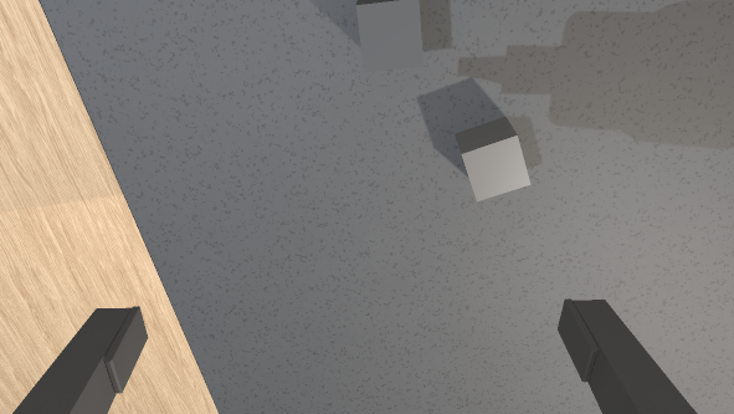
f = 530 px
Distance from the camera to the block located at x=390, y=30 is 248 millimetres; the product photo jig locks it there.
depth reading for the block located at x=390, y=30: 248 millimetres
